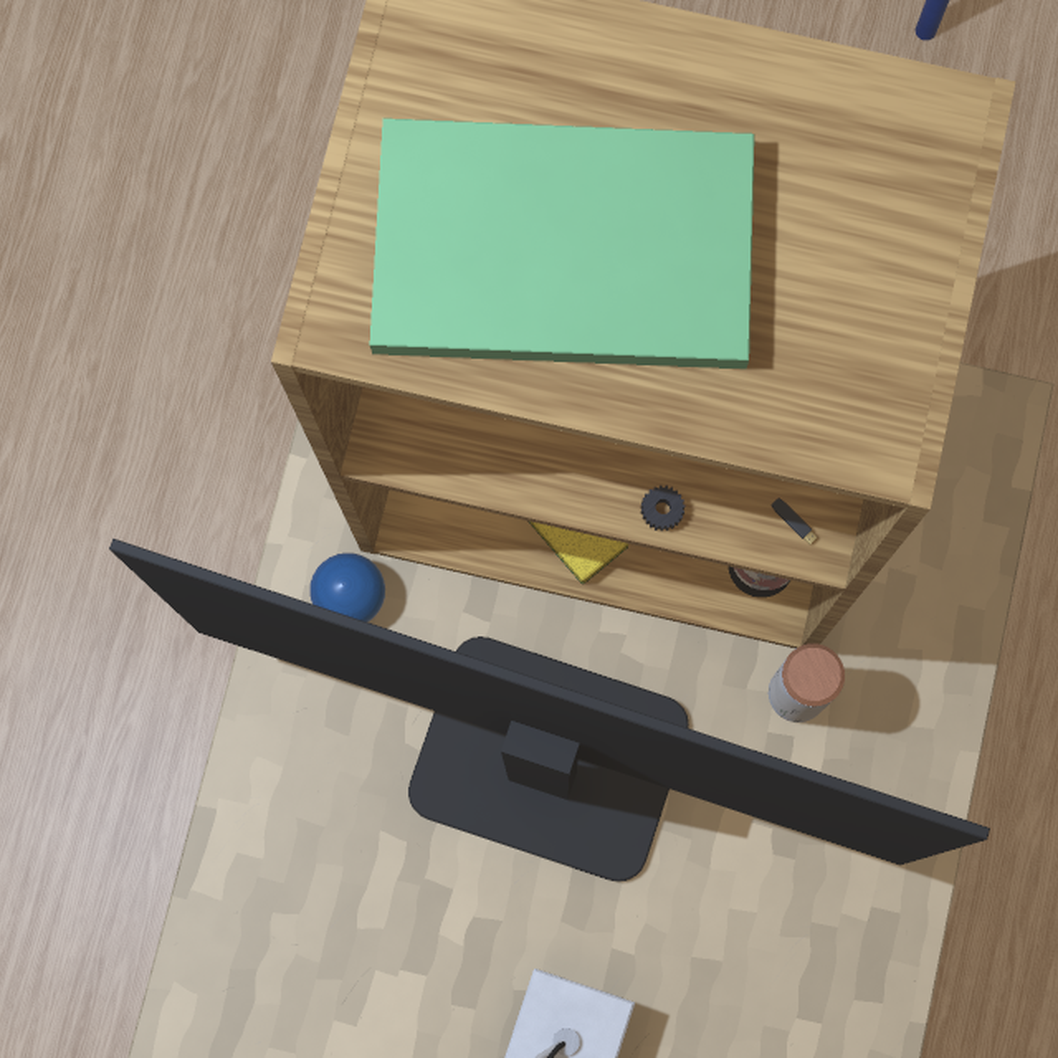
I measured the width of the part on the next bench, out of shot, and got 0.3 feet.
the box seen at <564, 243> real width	0.5 feet
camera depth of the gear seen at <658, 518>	5.5 feet
